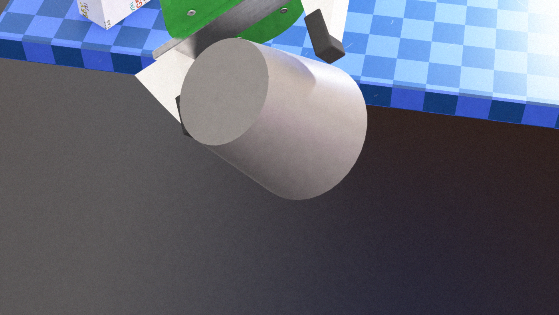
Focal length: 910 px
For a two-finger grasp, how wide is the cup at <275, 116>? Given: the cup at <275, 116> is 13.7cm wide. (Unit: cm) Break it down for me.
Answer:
Real span ≈ 13.7 cm (as stated)
There's nothing to calculate: the width is 13.7 cm.
